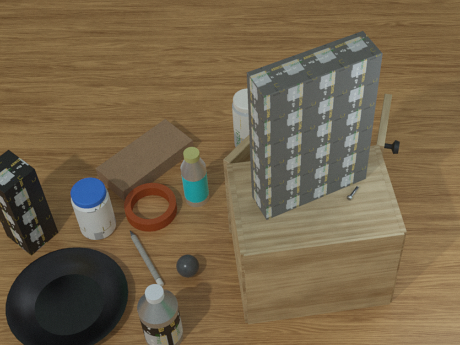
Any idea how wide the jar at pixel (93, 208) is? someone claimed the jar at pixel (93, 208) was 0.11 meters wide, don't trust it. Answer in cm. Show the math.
Distance ≈ 149.9 cm
Endpoints: (75, 214), (111, 202)
Apparent span = √((111 − 75)² + (214 − 202)²) = 38 px
Focal length ≈ 810 px
Physical span = distance × apparent span / focal length = 149.9 × 38 / 810 = 7.0 cm
